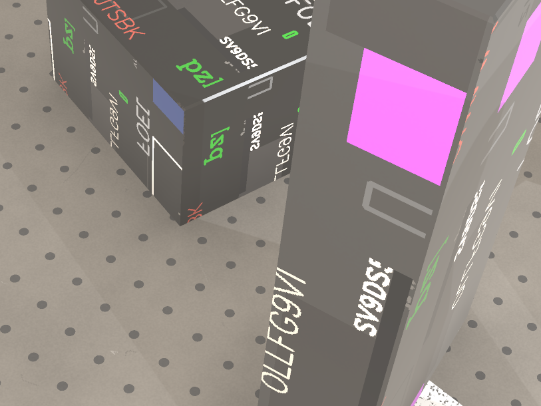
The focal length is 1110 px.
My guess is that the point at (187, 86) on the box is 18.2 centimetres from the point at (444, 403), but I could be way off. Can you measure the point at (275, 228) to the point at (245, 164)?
Roughly 2.7 centimetres in a straight line.
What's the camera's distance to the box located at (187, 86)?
Its depth is about 37.9 centimetres.
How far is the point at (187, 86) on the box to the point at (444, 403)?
Roughly 13.8 centimetres.
